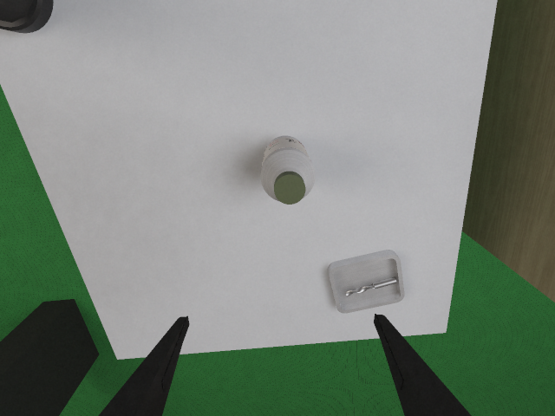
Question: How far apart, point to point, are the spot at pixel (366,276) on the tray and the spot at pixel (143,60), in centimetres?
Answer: 44.2 cm

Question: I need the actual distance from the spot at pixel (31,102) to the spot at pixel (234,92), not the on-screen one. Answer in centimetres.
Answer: 26.2 cm

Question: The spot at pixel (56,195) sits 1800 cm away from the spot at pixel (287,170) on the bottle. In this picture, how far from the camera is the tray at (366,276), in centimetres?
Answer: 48.1 cm

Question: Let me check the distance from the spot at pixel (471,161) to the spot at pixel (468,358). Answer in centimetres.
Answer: 195.2 cm

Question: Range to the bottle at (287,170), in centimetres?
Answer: 29 cm

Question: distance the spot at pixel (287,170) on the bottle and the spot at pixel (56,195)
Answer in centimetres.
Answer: About 35.8 cm, going by the photo. Is 1800 cm a typo?

